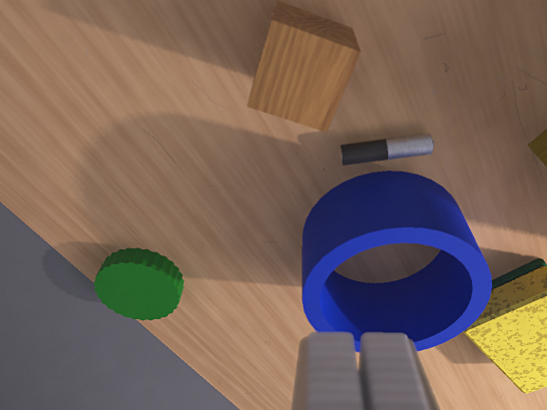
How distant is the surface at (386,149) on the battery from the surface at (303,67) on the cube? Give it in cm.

6.7 cm

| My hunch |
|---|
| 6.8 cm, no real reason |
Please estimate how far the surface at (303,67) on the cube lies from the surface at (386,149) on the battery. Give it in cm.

6.7 cm

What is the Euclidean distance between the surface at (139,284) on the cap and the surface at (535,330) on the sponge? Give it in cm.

24.6 cm

